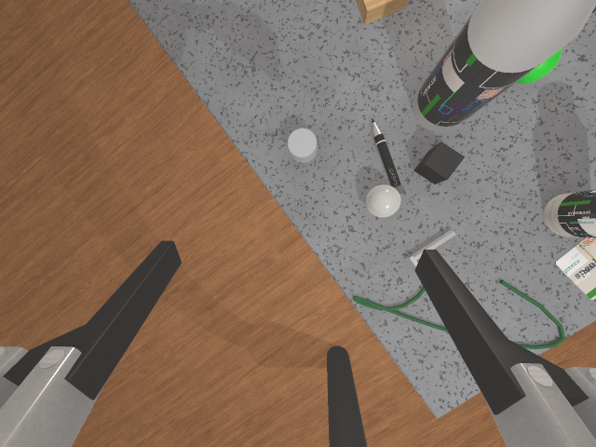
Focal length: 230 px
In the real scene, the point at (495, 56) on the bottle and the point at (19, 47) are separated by 1908 millimeters, point to point.
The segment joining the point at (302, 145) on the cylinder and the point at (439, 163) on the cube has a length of 146 millimeters.
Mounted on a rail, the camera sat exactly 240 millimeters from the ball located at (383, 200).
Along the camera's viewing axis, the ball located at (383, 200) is 240 millimeters out.
